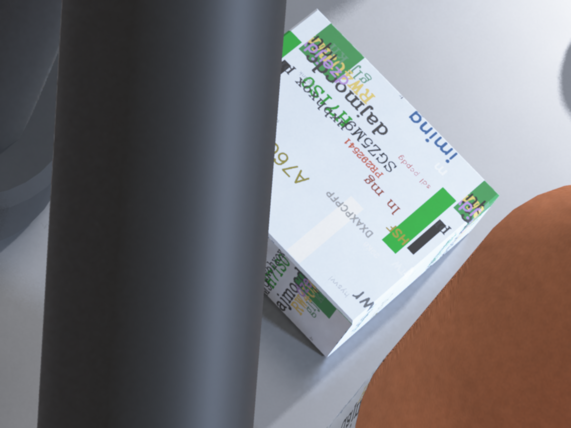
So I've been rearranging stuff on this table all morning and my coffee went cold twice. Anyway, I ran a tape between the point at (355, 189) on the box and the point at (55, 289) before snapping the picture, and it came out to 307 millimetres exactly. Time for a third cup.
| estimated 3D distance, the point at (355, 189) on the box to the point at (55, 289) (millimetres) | 307 |
